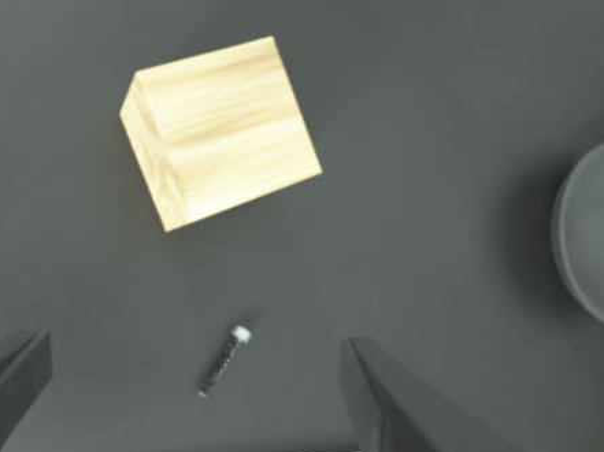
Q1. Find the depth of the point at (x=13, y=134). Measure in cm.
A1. 17.8 centimeters

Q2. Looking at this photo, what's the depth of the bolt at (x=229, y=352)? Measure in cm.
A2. 19.9 centimeters

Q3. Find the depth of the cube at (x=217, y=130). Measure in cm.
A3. 16.1 centimeters

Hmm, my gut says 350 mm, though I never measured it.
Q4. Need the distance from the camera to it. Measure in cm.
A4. 16.1 centimeters

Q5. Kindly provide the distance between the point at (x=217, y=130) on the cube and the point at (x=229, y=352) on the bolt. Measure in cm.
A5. 8.6 centimeters

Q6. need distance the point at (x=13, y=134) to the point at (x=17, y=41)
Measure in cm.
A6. 3.3 centimeters

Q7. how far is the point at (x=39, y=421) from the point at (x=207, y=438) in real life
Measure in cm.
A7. 6.1 centimeters

